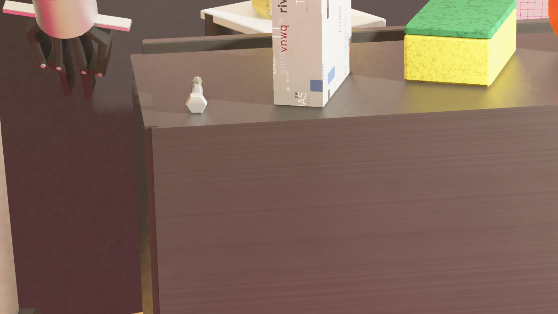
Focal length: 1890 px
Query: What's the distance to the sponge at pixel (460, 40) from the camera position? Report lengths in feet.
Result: Roughly 4.3 feet.
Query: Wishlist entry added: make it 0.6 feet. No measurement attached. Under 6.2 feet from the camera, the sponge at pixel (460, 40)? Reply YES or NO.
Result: YES.
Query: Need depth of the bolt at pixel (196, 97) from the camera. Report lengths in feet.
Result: Roughly 4.1 feet.
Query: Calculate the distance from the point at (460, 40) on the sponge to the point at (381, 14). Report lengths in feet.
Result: Roughly 2.6 feet.
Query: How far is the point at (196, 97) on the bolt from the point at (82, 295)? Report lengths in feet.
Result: Roughly 2.7 feet.
